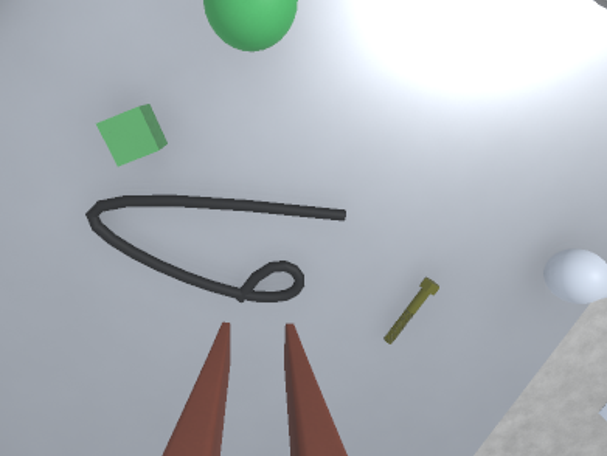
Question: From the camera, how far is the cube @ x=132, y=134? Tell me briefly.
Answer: Roughly 18 cm from the viewpoint.

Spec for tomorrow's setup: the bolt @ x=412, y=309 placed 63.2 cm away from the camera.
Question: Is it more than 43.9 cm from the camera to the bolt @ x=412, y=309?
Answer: no

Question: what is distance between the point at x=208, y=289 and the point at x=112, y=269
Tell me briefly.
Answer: ~5.5 cm

